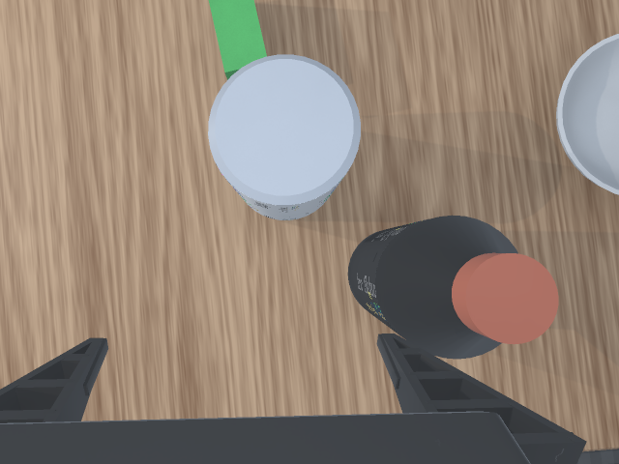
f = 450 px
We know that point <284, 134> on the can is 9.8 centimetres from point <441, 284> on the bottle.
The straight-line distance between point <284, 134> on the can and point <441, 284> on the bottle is 9.8 centimetres.
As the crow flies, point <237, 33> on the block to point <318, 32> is 7.3 centimetres.
